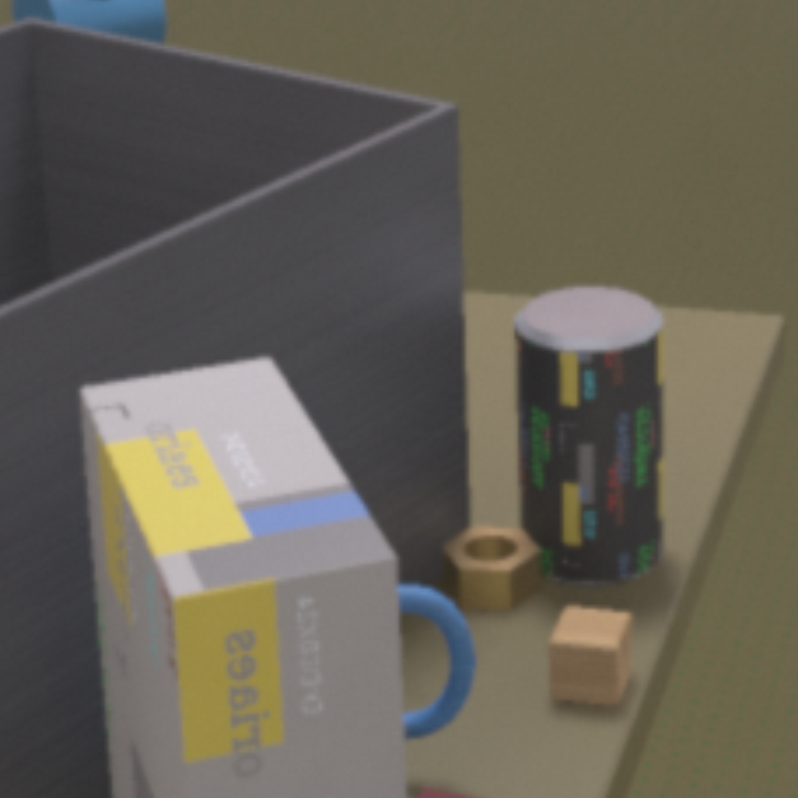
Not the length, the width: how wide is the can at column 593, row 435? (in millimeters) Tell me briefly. Approximately 64 mm.
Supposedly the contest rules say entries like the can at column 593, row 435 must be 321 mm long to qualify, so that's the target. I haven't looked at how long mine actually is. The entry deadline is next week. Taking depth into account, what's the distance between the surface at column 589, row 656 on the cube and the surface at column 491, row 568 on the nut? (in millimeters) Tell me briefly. About 90 mm apart.
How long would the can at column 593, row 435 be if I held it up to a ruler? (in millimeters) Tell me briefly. Around 133 mm, longest side.
